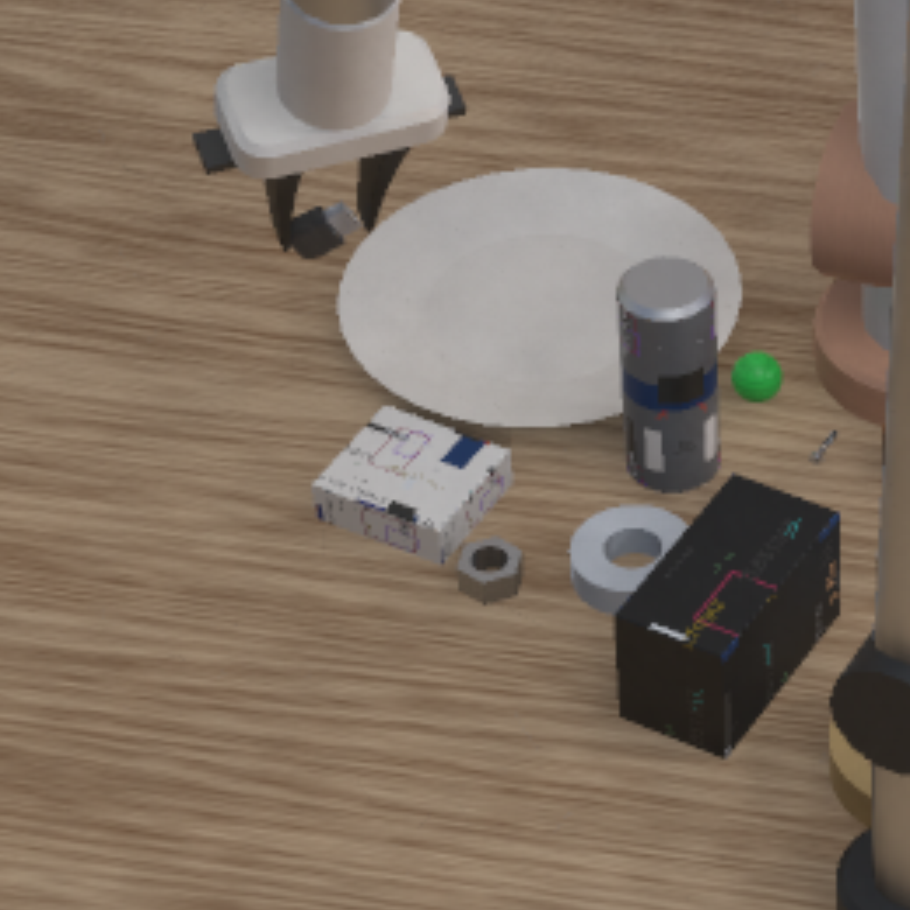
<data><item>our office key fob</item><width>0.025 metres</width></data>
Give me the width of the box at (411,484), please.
0.09 metres.

